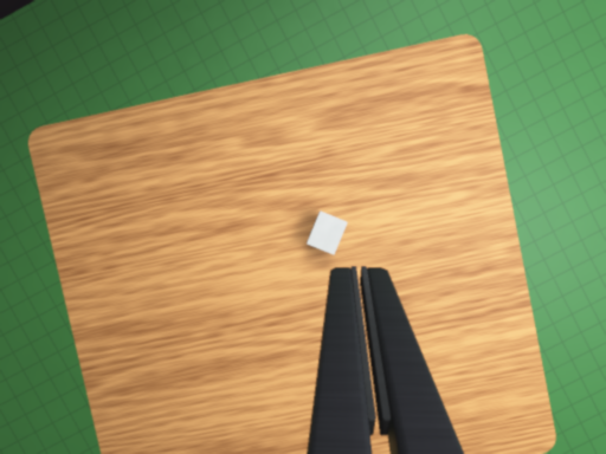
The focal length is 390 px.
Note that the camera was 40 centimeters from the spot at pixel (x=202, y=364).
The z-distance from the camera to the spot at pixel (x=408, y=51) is 39 centimeters.
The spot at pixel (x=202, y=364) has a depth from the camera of 40 centimeters.
